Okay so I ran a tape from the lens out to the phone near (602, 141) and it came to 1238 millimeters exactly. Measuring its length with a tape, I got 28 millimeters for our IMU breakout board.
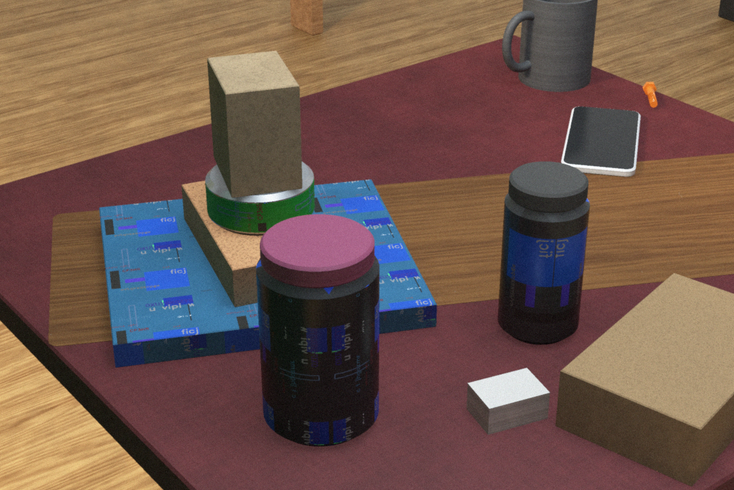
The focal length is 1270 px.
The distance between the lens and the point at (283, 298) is 784 millimeters.
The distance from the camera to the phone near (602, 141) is 1238 millimeters.
